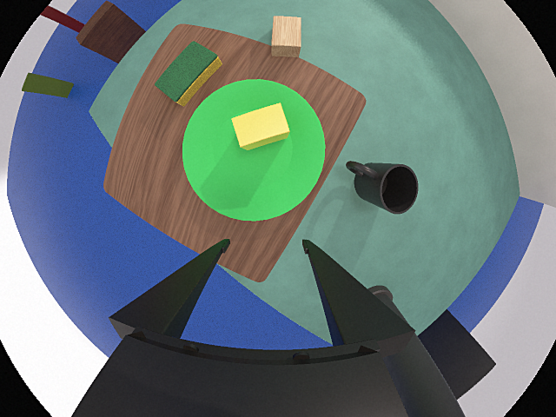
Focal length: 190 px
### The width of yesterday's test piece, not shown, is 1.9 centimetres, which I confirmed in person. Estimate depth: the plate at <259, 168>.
28.2 centimetres

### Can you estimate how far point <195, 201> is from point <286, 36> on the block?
30 centimetres

